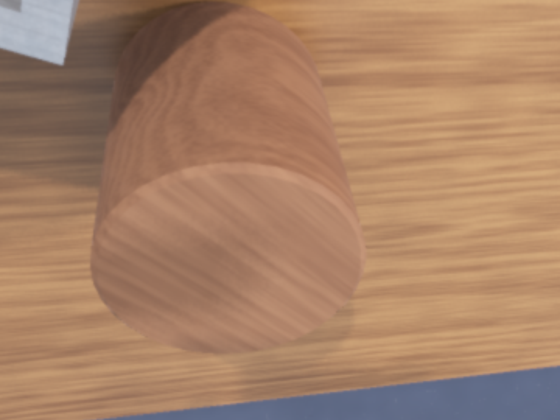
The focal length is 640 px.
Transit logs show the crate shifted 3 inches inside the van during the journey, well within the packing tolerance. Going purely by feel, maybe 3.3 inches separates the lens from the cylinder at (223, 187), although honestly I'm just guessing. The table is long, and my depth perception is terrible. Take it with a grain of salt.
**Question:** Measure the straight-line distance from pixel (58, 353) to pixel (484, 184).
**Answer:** 6.5 inches.

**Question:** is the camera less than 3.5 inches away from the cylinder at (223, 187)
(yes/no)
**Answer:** No.

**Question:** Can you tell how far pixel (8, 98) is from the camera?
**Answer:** 6.8 inches.

